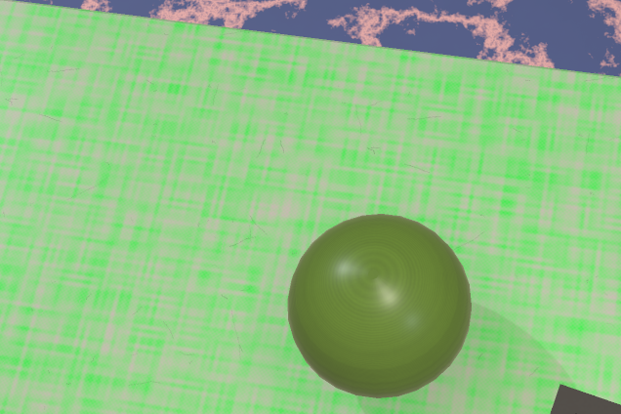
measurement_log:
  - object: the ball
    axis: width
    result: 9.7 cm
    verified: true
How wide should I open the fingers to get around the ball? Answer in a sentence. The span of the ball from edge to edge is 9.7 cm.
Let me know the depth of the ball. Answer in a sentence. The distance between the lens and the ball is 62.3 cm.
